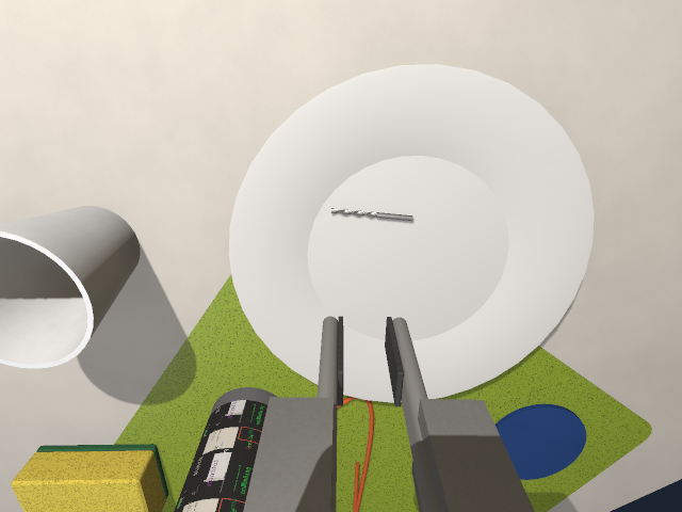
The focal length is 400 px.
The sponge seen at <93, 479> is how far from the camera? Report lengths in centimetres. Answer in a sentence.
Along the camera's viewing axis, the sponge seen at <93, 479> is 32.9 centimetres out.
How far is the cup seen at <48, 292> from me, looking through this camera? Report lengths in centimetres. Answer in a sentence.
The cup seen at <48, 292> is at a depth of 26.5 centimetres.
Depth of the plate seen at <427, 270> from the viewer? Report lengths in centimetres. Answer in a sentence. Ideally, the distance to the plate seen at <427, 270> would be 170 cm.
Measured from the camera, the plate seen at <427, 270> is 29.3 centimetres away.
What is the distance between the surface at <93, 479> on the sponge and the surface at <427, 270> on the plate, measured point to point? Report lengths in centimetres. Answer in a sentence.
The direct distance between the surface at <93, 479> on the sponge and the surface at <427, 270> on the plate works out to 32.2 centimetres.
